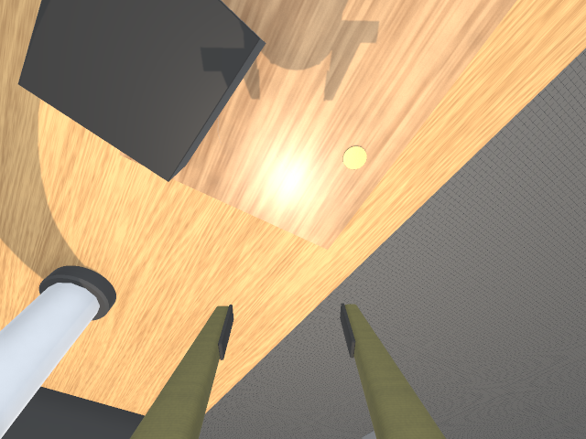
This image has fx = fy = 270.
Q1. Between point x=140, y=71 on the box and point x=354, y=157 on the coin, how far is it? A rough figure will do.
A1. Close to 21 cm.

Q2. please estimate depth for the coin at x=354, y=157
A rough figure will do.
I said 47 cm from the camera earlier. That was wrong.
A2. Around 28 cm.

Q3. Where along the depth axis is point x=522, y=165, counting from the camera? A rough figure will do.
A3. 99 cm, roughly.

